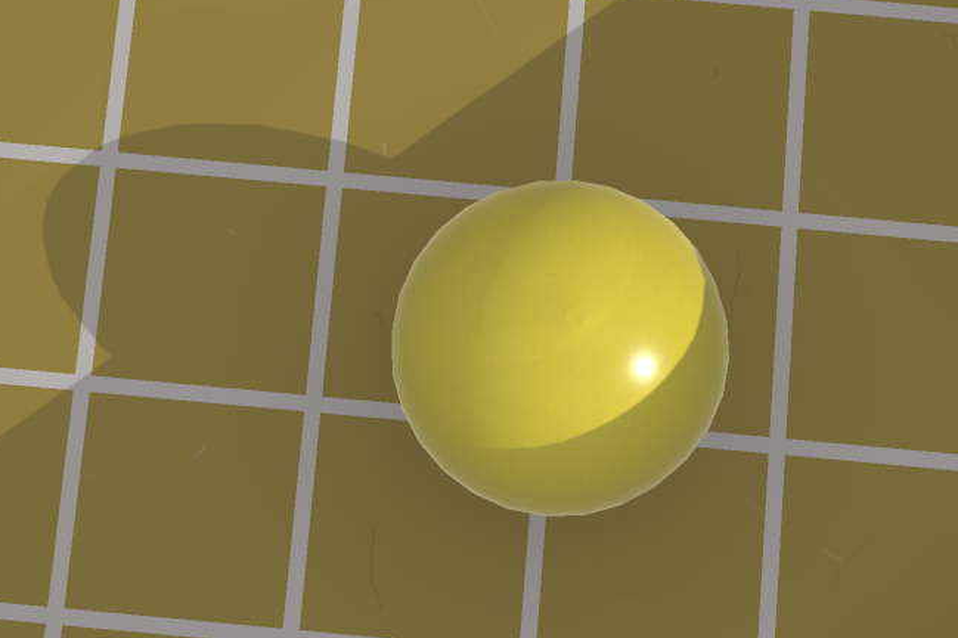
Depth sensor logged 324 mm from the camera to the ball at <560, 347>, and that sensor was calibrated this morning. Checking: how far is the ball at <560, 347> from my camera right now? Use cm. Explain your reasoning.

Depth = 32.4 cm, as given
No estimate is needed, so the answer is 32.4 cm.
